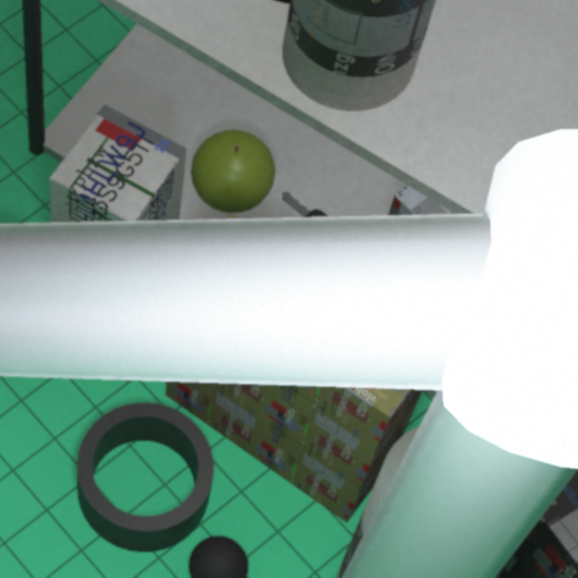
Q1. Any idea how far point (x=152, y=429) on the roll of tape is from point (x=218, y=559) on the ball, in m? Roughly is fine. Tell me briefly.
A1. About 0.1 m, straight-line.

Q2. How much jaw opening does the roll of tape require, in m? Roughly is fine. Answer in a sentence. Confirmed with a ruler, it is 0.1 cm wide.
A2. 0.1 cm can't be right. It looks like about 0.1 m.

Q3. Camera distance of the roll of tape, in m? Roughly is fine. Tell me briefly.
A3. Looks like 1.3 m.

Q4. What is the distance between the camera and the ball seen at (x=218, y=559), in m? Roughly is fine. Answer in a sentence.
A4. It's 1.3 m away.

